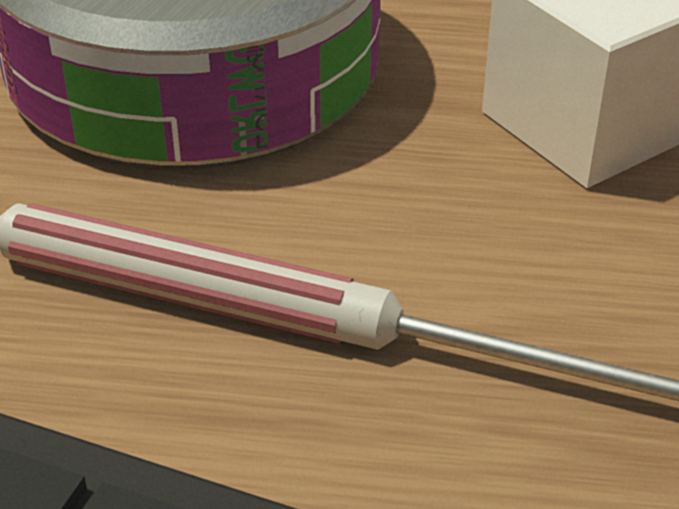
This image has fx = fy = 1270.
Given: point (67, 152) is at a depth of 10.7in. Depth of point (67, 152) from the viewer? 10.7in
